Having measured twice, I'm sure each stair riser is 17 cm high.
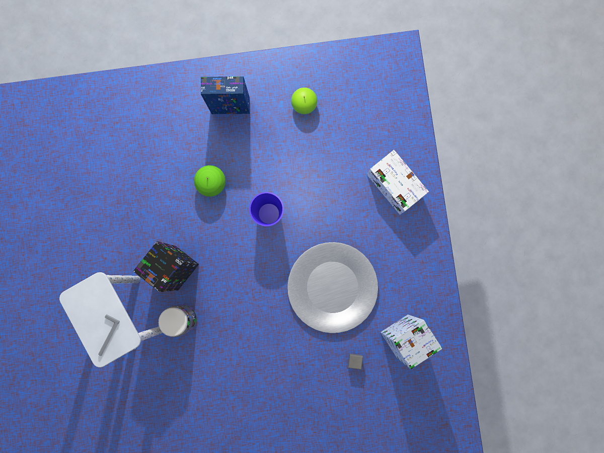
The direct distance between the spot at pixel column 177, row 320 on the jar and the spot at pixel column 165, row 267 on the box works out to 14 cm.
